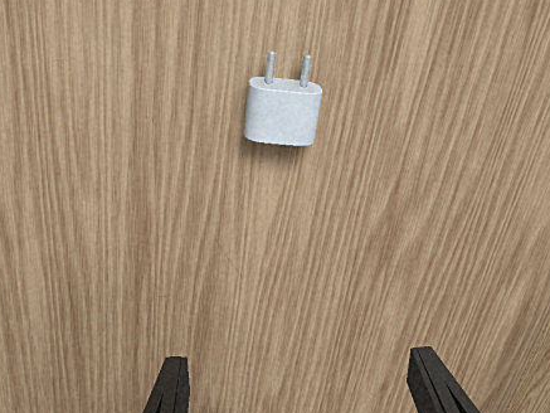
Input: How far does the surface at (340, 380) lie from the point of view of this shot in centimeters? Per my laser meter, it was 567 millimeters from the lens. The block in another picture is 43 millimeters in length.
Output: 56.7cm.
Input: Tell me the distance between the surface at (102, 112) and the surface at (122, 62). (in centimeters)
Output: Roughly 4.2cm.
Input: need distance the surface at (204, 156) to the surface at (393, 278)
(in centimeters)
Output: Roughly 20.4cm.
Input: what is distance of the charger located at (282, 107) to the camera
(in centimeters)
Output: Roughly 39.3cm.
